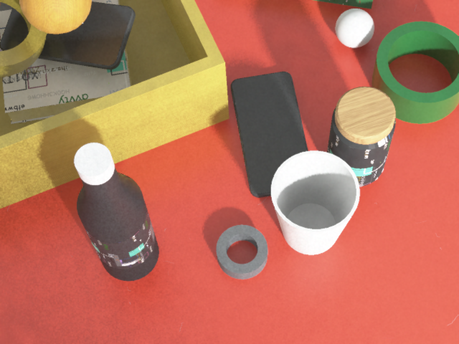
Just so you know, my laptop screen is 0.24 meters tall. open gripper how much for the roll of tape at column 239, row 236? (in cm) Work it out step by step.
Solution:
Distance: about 94.7 cm
Edge pixels: (216, 252), (267, 252)
Apparent size = 267 - 216 = 51 px
Focal length: about 950 px
True size = distance * apparent size / focal length = 94.7 * 51 / 950 = 5.1 cm
